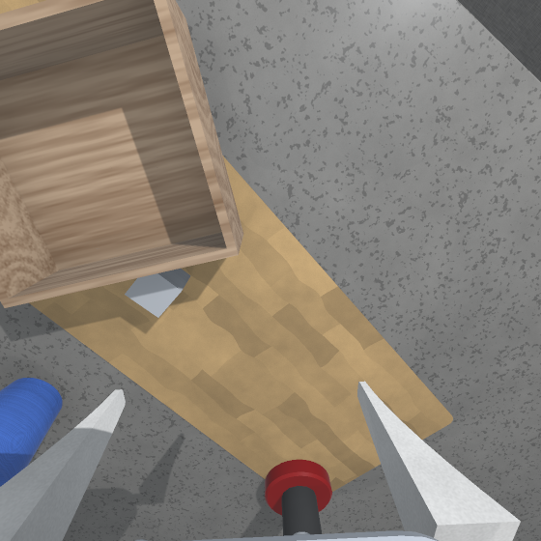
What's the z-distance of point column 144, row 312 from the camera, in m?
~0.316m
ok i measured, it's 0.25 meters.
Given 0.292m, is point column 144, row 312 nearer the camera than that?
yes
